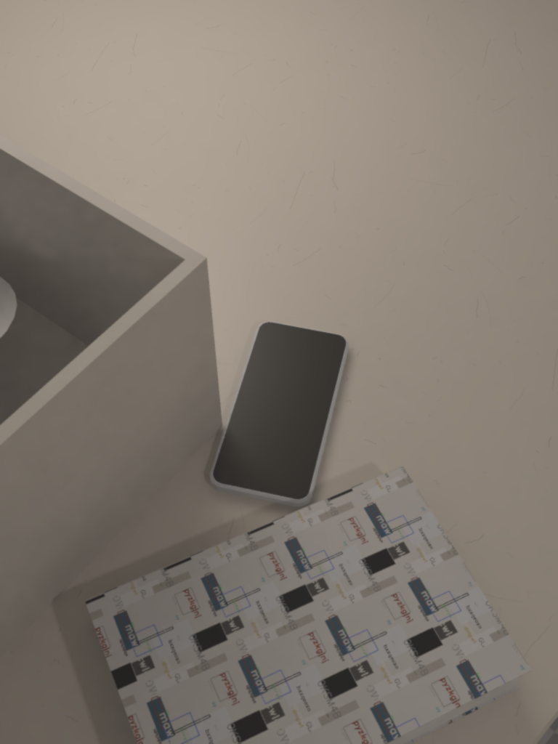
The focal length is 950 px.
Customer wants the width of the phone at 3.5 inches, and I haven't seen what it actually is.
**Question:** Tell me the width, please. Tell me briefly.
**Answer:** Width-wise, the phone comes in at 2.7 inches.

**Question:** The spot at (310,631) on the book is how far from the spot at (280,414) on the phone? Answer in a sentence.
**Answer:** A straight line from the spot at (280,414) on the phone to the spot at (310,631) on the book would be 6.5 inches long.

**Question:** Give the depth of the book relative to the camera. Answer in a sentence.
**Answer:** In camera coordinates, the book has a depth of 21.2 inches.

